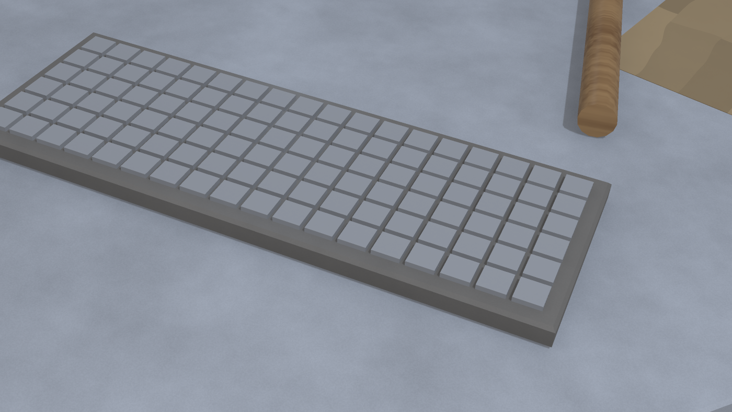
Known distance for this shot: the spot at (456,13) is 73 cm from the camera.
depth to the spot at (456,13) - 73 cm.
